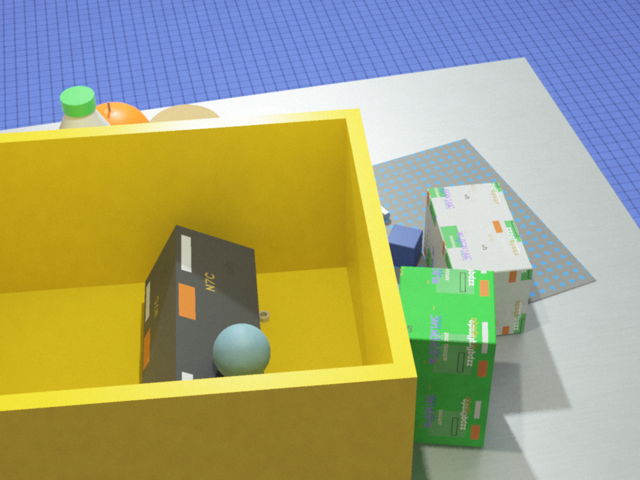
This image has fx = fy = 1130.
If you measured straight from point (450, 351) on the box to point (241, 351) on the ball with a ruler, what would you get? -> 15.2 centimeters.
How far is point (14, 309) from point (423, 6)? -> 196.6 centimeters.
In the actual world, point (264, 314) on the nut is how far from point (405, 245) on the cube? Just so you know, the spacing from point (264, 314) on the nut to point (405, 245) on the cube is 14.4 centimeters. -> 14.4 centimeters.
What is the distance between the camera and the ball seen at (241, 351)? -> 81.6 centimeters.
